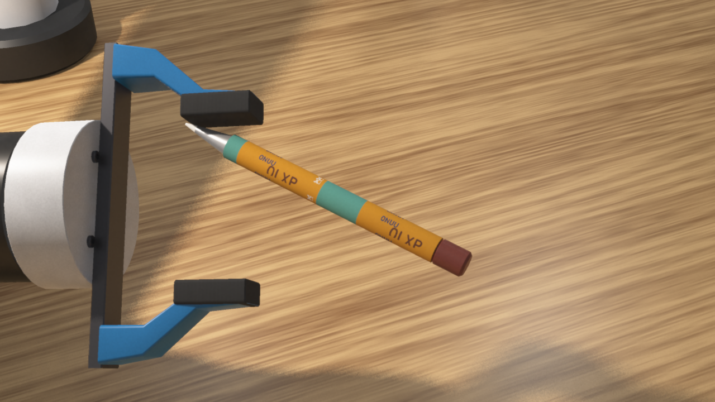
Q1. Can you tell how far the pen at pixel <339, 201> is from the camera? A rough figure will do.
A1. 0.35 metres.

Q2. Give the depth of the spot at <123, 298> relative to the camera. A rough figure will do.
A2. 0.51 metres.

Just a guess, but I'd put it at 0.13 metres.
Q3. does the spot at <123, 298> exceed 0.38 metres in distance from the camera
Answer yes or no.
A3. Yes.

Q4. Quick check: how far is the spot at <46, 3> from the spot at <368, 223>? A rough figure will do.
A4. 0.47 metres.

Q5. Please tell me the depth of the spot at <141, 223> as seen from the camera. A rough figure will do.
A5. 0.57 metres.

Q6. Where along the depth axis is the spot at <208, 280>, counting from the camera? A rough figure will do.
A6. 0.35 metres.

